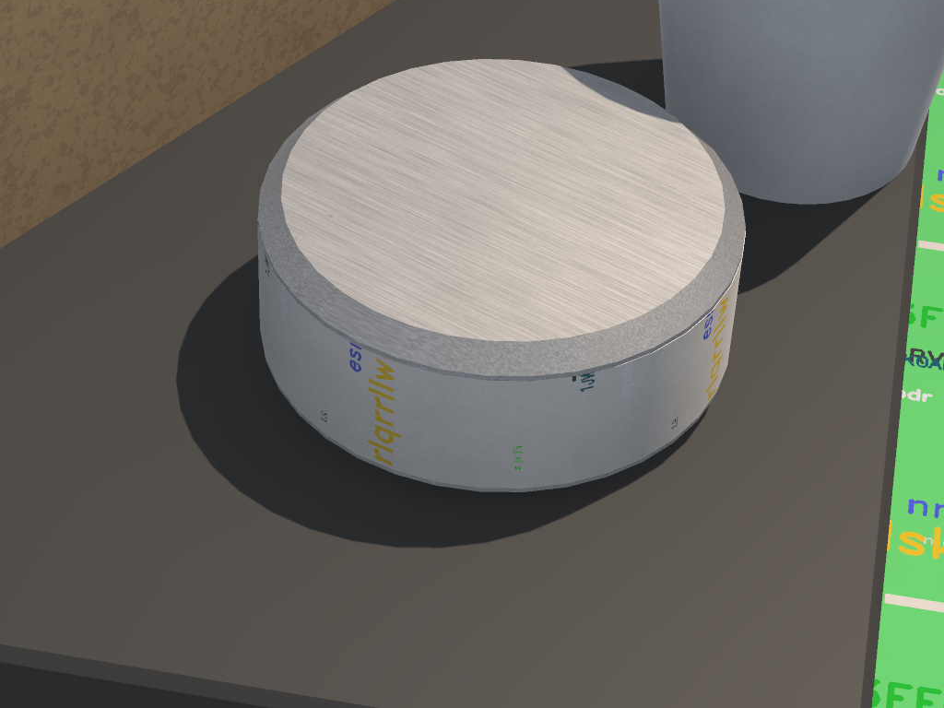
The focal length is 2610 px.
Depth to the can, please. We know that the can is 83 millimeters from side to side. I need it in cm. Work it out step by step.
Actual size = 8.3 cm, as given
Endpoints: (258, 243), (734, 307)
Apparent size = √((734 - 258)² + (307 - 243)²) = 480 px
Distance from the camera = focal length × actual size / apparent size = 2610 × 8.3 / 480 = 45.1 cm
